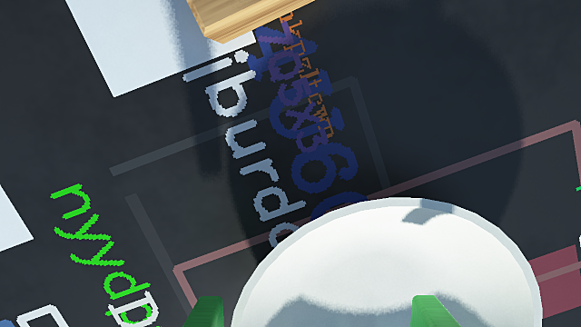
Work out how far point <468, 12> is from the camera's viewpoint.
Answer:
Approximately 128 mm.
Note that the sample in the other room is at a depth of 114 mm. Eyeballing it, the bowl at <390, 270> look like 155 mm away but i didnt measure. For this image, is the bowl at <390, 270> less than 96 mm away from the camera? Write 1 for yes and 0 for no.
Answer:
0
